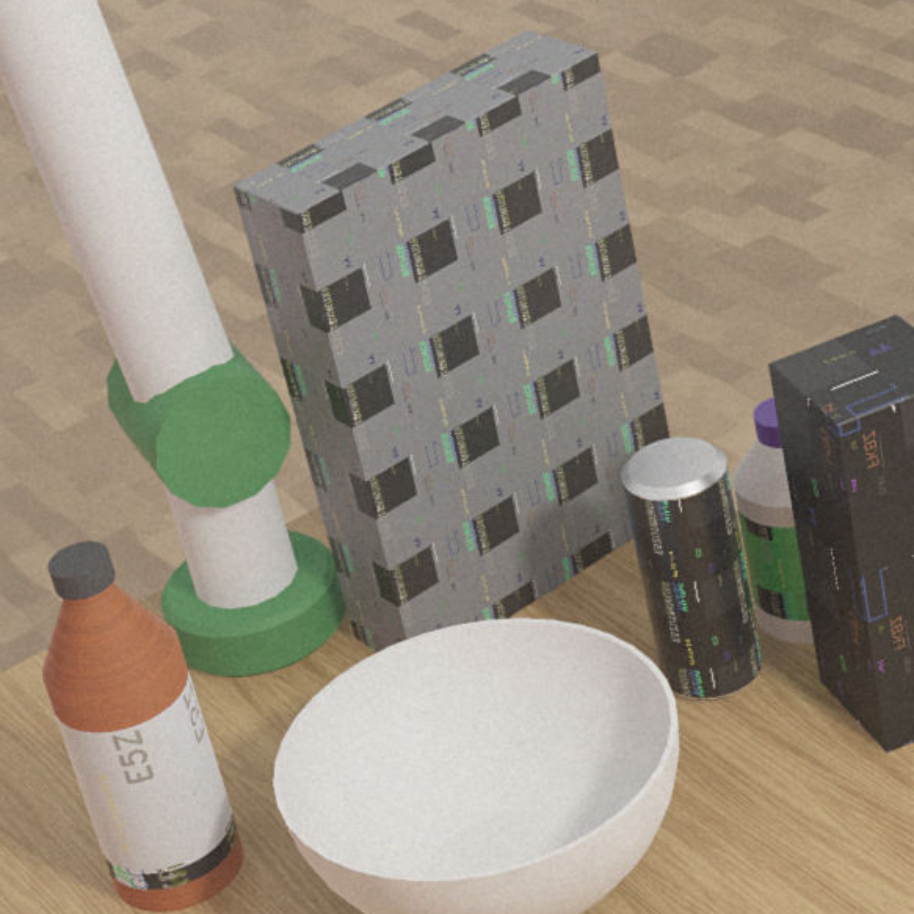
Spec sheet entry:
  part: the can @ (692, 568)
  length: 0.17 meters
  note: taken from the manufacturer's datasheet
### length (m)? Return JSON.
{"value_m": 0.17}

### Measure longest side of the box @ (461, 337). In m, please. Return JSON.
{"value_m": 0.36}

